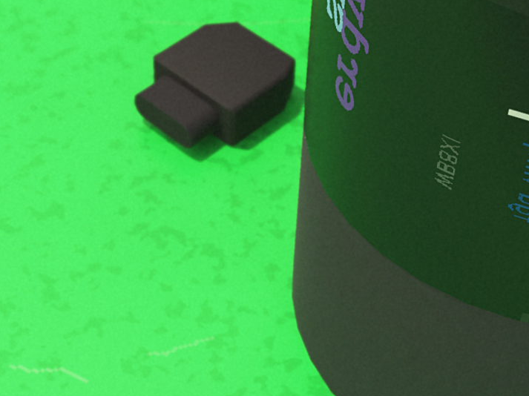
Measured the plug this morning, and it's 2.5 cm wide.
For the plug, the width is 2.5 cm.
